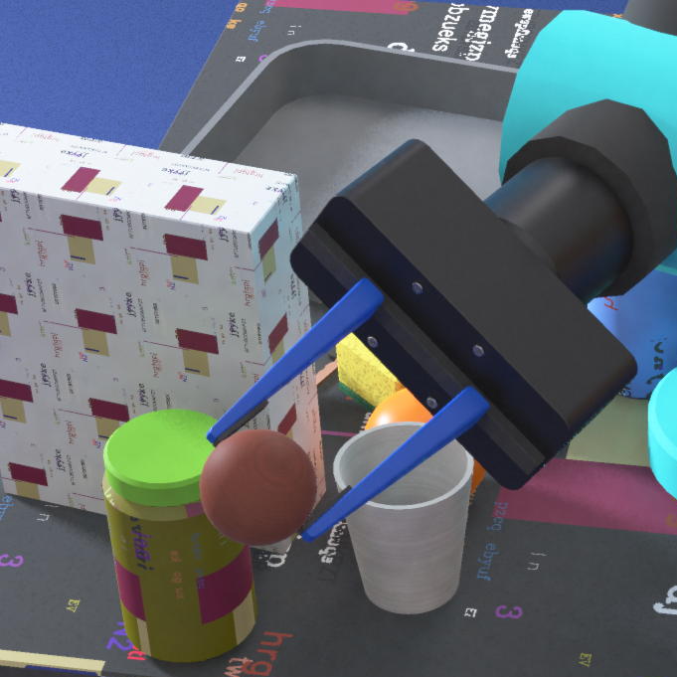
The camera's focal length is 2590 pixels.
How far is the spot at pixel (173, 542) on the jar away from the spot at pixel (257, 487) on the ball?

14.5 in

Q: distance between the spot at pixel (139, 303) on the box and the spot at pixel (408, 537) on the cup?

7.2 in

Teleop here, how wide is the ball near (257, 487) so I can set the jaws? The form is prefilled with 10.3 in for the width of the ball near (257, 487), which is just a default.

1.6 in

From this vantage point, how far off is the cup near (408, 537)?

52.1 in

